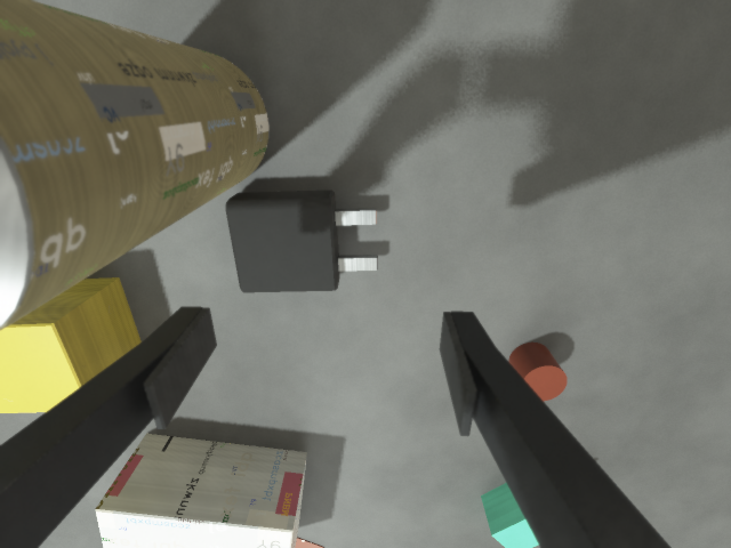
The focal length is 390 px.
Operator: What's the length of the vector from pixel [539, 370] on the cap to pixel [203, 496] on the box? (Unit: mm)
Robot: 188 millimetres
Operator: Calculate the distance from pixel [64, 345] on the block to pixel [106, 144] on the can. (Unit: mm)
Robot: 137 millimetres
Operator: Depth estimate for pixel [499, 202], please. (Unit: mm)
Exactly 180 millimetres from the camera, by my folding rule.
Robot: 180 millimetres
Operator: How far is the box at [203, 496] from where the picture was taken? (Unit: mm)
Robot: 211 millimetres
